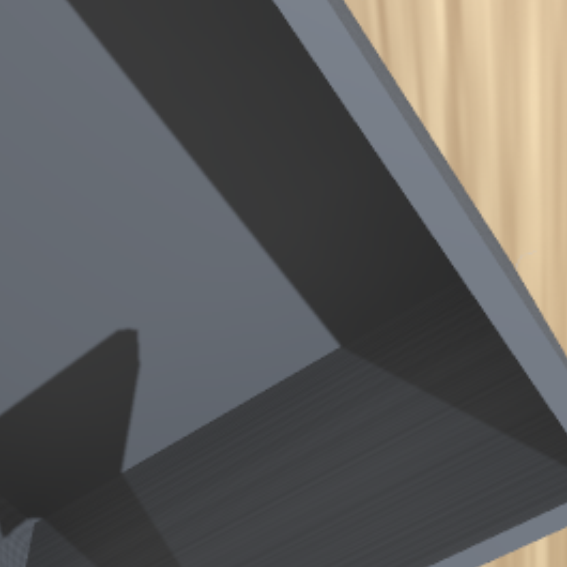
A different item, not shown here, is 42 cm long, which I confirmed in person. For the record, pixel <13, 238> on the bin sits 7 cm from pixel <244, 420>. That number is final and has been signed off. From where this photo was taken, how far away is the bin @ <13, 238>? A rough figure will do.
About 21 cm.

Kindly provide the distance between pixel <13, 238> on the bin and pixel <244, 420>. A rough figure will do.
7 cm.

